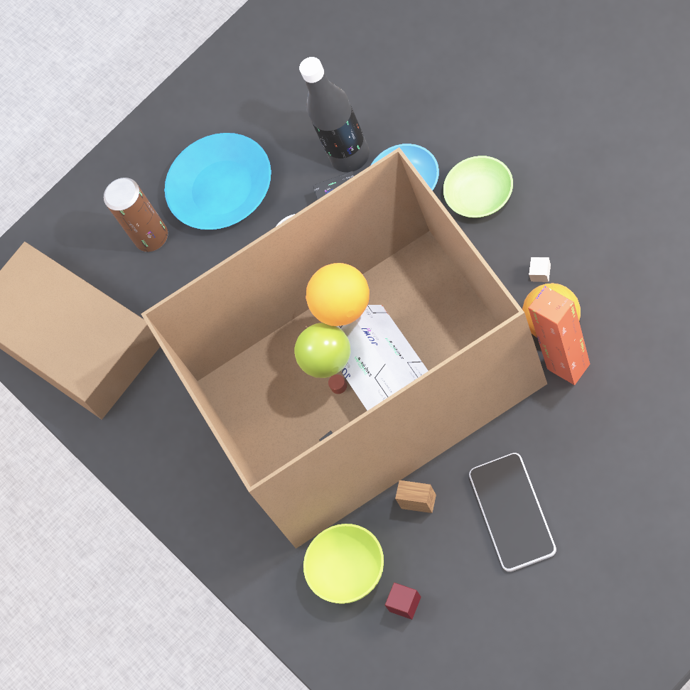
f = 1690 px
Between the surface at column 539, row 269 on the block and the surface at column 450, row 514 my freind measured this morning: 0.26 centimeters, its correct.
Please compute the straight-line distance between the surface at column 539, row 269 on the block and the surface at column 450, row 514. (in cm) About 36 centimeters, going by the photo. Is 0.26 centimeters a typo?
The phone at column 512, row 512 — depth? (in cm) 218 centimeters.
